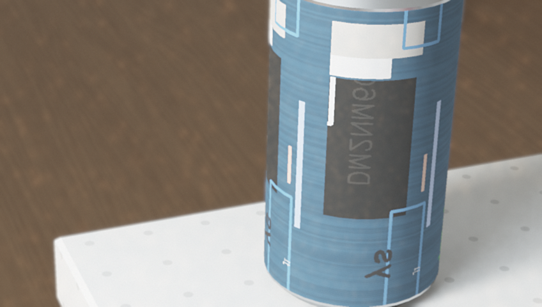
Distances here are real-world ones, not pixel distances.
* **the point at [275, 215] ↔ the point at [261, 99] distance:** 201.7 cm.
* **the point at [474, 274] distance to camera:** 52.8 cm.
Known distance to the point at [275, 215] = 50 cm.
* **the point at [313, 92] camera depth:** 46.4 cm.
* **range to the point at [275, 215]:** 50 cm.
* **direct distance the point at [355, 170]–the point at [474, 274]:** 8.4 cm.
